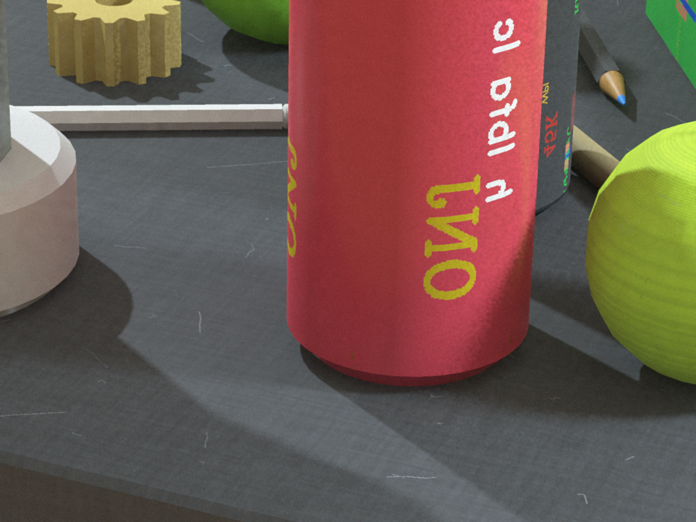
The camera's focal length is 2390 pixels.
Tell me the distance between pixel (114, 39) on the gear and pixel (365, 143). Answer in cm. 21.9 cm
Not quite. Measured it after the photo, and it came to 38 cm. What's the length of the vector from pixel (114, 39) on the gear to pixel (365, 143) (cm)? 38 cm
